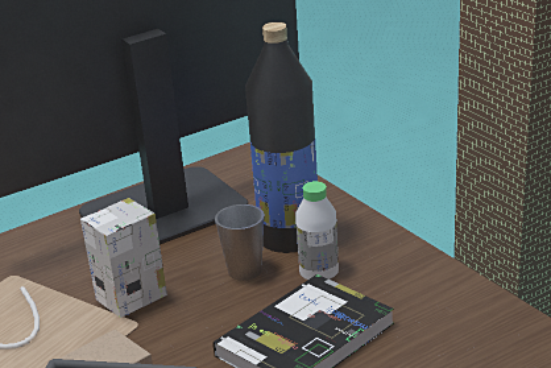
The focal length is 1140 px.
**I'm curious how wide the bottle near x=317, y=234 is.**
0.05 m

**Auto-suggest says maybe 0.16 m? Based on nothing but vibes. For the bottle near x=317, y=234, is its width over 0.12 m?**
no

